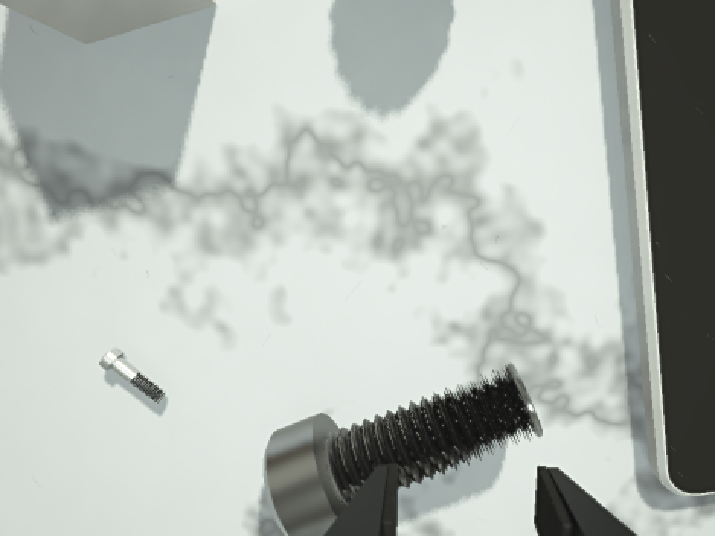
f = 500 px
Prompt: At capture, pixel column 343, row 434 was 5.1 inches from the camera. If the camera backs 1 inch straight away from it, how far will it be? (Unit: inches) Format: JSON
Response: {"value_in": 6.1}

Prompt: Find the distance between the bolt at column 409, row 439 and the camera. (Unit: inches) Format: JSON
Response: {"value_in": 4.7}

